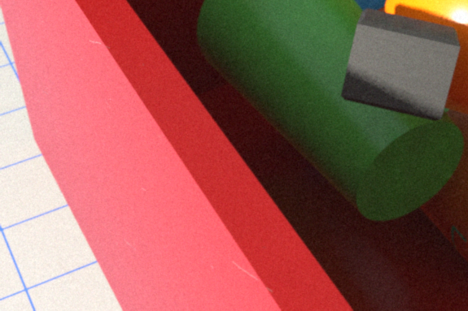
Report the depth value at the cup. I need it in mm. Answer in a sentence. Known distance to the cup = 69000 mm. 69000 mm can't be right. It looks like about 351 mm.
